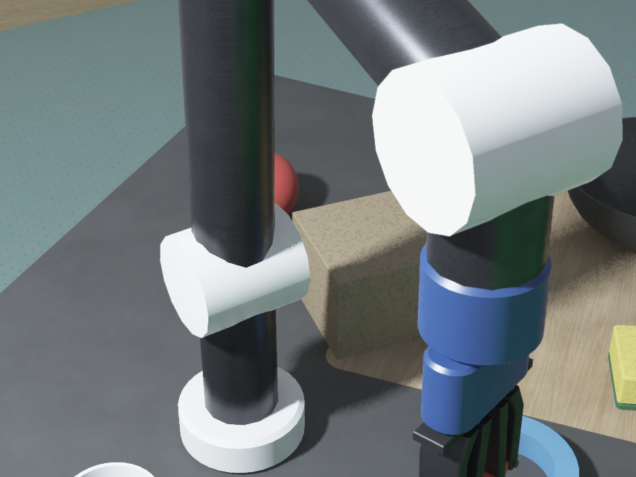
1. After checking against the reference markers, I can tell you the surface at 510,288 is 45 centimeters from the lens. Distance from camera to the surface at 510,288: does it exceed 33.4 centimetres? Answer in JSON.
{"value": true}
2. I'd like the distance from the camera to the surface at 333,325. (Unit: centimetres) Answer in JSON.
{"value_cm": 82.9}
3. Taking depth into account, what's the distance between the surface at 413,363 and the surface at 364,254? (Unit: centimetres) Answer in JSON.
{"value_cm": 8.6}
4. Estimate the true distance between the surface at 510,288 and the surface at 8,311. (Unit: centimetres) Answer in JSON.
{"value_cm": 53}
